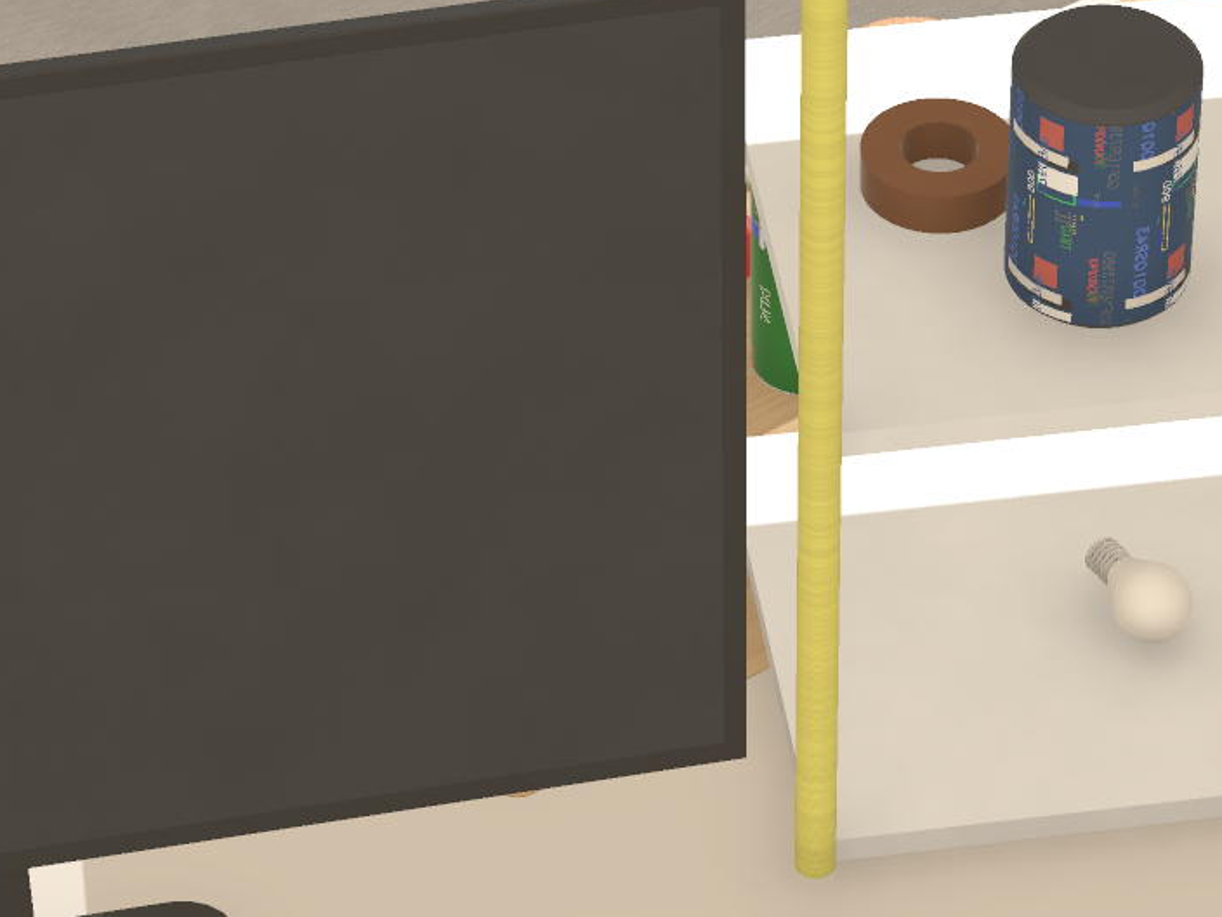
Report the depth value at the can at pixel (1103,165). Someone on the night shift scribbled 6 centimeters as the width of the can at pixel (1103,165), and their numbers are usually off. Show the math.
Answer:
Physical span ≈ 7.2 cm
Edge pixels: (1009, 162), (1196, 170)
Apparent span = √((1196 − 1009)² + (170 − 162)²) = 187 px
Focal length ≈ 5410 px
Distance from the camera = focal length × physical span / apparent span = 5410 × 7.2 / 187 = 208.3 cm
